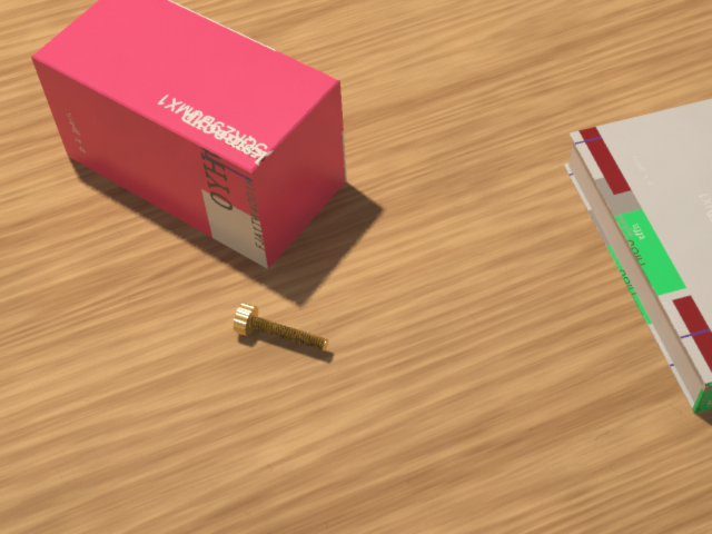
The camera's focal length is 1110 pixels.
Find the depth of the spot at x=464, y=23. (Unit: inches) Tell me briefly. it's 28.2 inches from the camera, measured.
Using the given value, 28.2 inches.

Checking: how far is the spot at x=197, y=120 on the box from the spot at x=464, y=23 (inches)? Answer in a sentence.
It comes to 9.1 inches.

